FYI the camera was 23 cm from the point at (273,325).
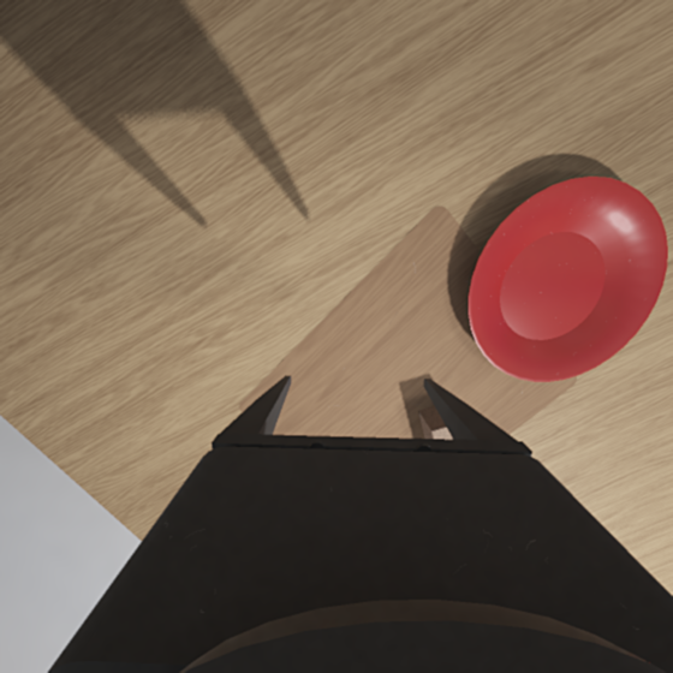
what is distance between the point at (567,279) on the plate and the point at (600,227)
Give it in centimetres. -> approximately 4.5 cm
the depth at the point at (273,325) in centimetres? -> 23 cm
